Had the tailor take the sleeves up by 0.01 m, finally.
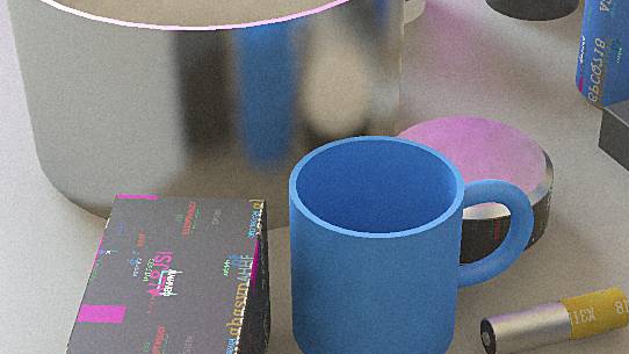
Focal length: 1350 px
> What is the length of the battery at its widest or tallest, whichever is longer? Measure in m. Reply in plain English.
About 0.068 m, I think.
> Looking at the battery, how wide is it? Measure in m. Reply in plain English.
0.017 m or so.
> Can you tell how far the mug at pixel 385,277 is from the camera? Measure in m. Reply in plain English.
Looks like 0.544 m.
